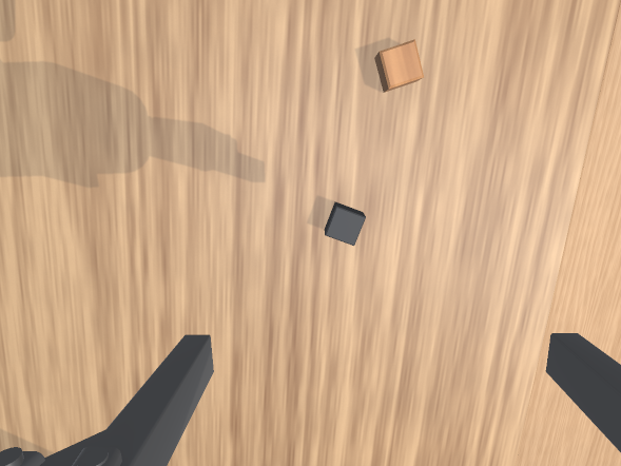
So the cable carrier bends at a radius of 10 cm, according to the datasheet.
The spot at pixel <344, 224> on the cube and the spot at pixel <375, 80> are 9.4 cm apart.
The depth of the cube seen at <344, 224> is 25.6 cm.
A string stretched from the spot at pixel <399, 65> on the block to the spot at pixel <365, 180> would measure 7.4 cm.
